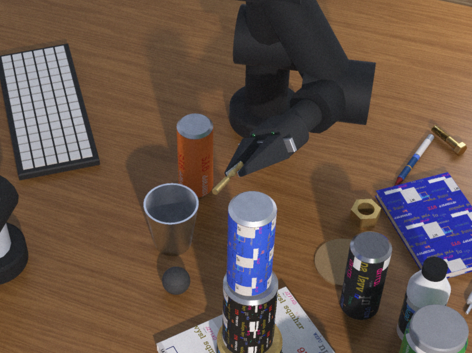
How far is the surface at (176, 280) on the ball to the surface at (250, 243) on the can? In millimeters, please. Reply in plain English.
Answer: I'd say 288 mm.
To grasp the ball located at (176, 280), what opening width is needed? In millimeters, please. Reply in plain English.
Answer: Approximately 38 mm.
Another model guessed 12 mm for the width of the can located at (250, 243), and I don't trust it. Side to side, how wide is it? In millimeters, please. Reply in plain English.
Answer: Around 51 mm across.
